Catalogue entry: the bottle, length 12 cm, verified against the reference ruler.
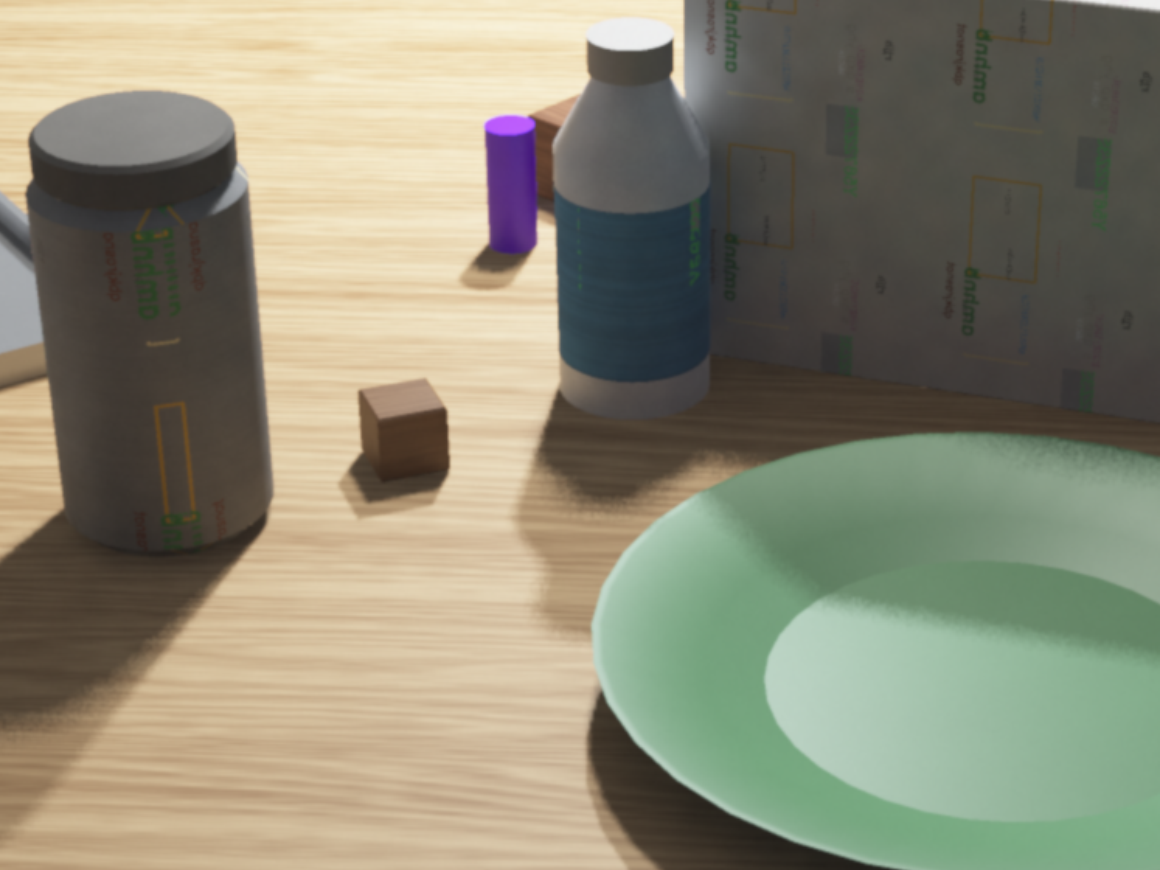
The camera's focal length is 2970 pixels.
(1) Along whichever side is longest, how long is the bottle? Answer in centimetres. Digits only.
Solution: 12
